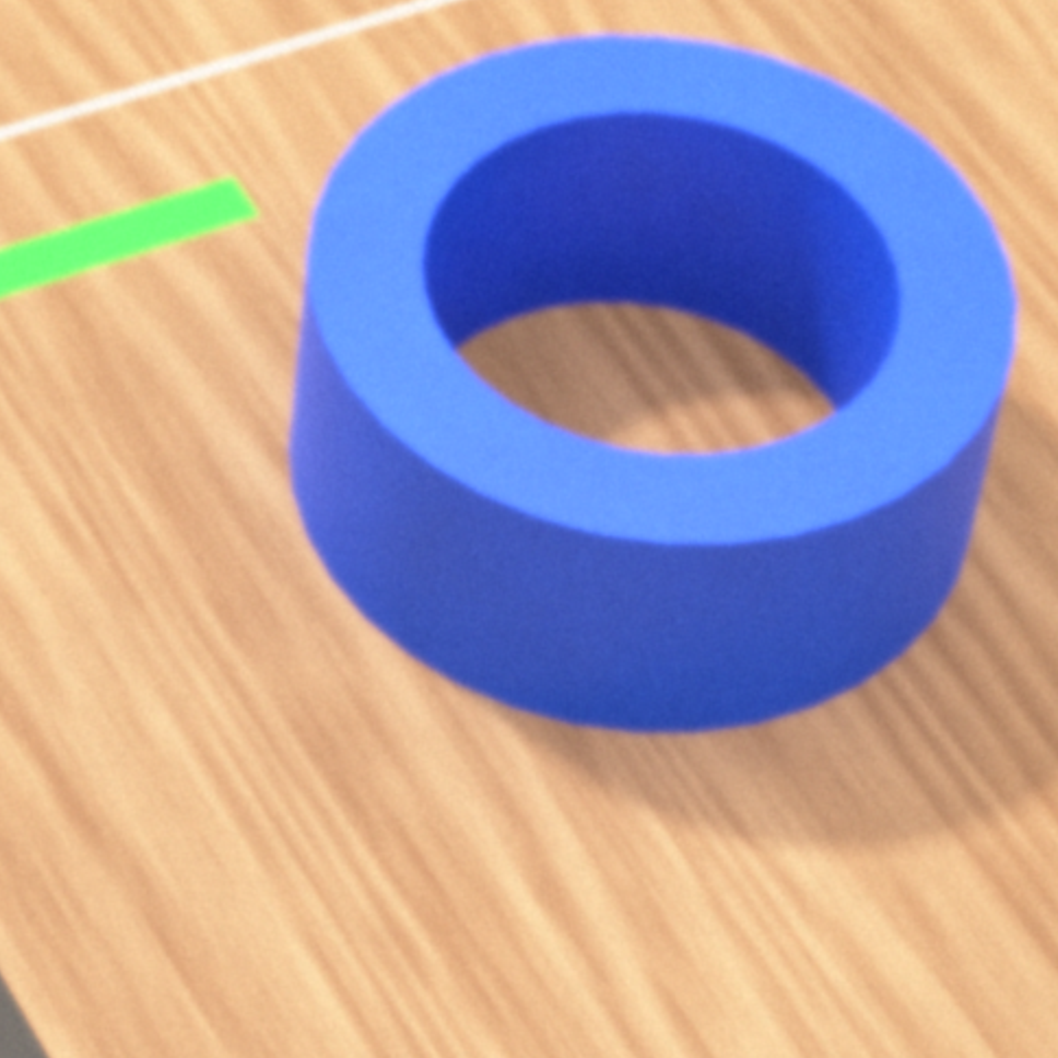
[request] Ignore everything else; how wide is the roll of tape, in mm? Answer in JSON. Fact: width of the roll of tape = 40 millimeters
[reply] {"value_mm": 40}
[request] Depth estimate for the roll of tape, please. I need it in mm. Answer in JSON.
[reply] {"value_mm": 320}
